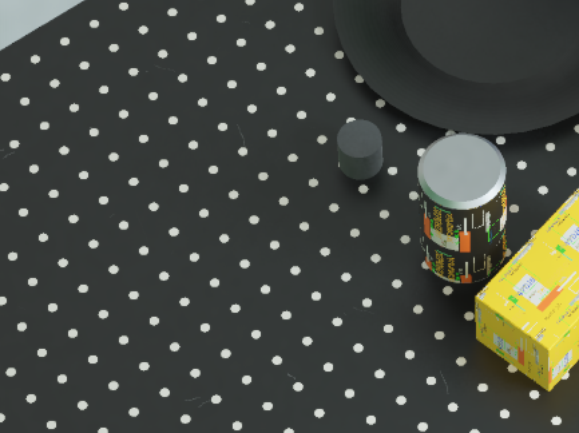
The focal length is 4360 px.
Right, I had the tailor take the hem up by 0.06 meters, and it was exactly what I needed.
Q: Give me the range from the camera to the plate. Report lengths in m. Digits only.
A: 3.47
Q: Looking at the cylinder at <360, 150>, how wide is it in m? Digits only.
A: 0.03
